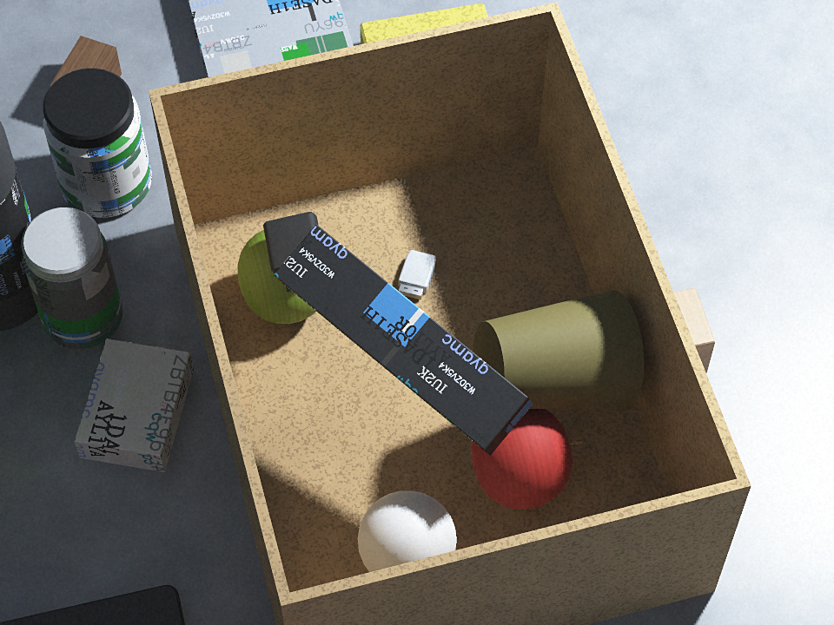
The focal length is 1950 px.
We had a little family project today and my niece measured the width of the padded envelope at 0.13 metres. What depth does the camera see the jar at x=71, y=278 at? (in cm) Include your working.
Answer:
Actual span ≈ 5.9 cm
Edge pixels: (30, 288), (112, 267)
Span in the image = √((112 - 30)² + (288 - 267)²) = 85 px
Depth = focal length × actual span / span in the image = 1950 × 5.9 / 85 = 135.4 cm
